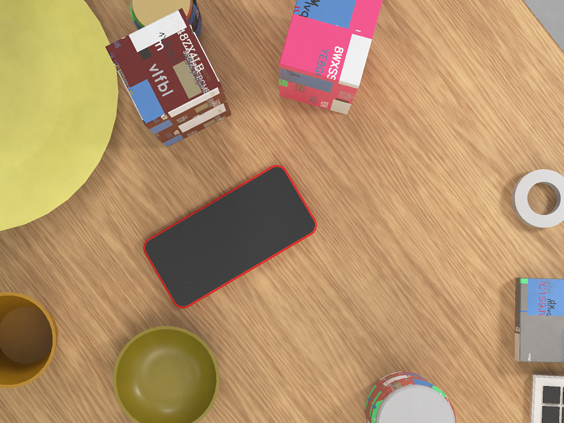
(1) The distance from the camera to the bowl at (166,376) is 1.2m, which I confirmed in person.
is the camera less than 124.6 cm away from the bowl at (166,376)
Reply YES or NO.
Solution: YES
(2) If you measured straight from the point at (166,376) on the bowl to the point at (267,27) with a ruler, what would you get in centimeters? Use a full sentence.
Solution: The vector from the point at (166,376) on the bowl to the point at (267,27) has a length of 33.3 cm.
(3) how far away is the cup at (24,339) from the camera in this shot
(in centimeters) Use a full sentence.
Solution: The camera is separated from the cup at (24,339) by 120.1 cm.
